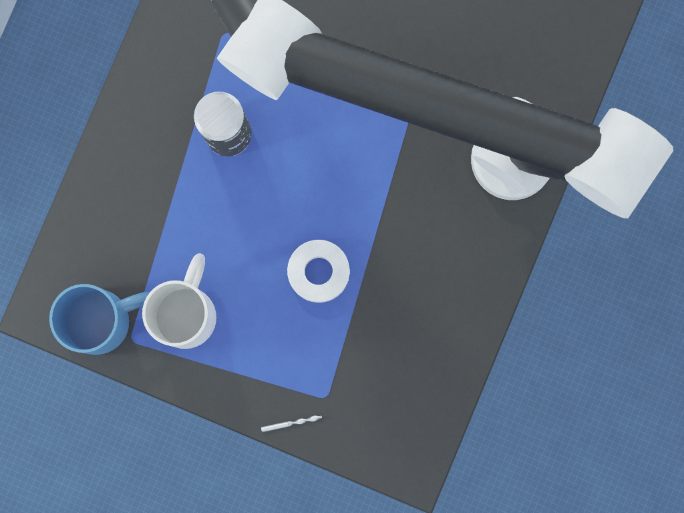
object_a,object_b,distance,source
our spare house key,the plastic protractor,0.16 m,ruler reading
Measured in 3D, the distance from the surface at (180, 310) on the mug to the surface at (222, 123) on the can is 0.24 m.
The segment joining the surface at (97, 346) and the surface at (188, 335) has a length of 0.12 m.
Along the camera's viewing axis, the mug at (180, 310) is 2.03 m out.
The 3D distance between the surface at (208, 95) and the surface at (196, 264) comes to 0.18 m.
